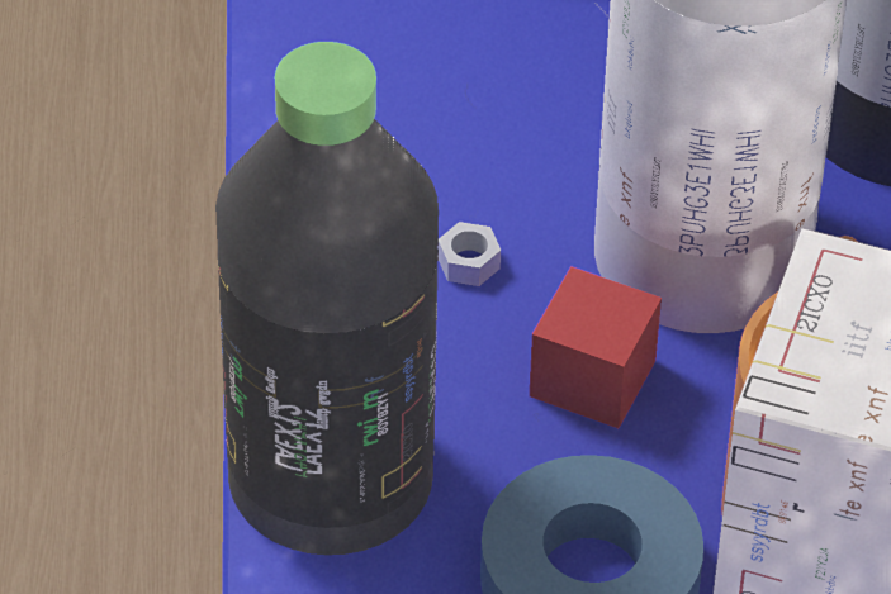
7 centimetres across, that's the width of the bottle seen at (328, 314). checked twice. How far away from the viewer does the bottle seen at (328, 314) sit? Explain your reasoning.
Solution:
Actual span ≈ 7.0 cm (from the question)
Edge pixels: (219, 298), (436, 298)
Span in the image = 436 − 219 = 217 px
Focal length ≈ 3750 px
Depth = focal length × actual span / span in the image = 3750 × 7.0 / 217 = 121.0 cm
